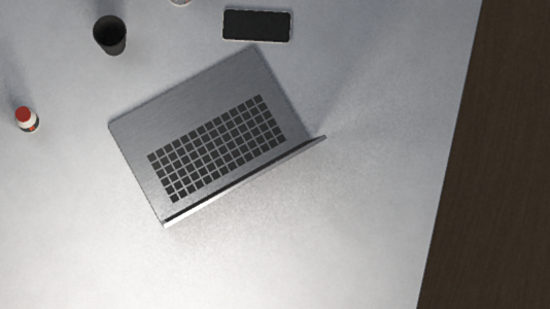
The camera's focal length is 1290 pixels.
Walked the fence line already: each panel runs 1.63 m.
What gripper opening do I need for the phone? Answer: 0.07 m
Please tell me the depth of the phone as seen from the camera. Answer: 2.68 m
